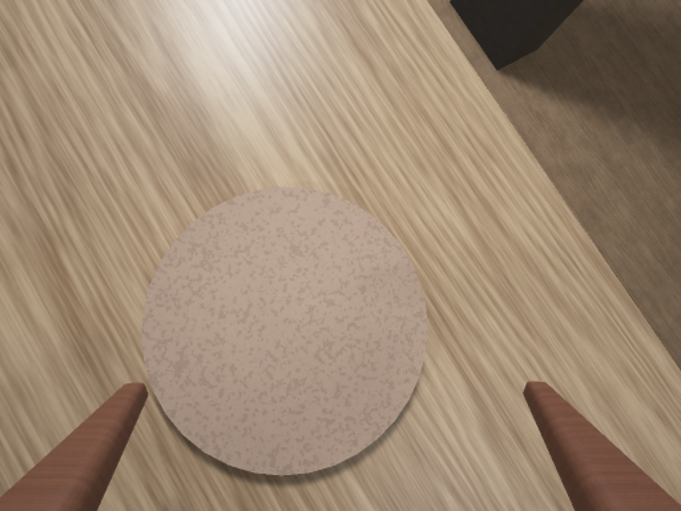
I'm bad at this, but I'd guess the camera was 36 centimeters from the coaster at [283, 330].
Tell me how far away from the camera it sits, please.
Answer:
The range from the camera to the coaster at [283, 330] is 13.7 centimeters.
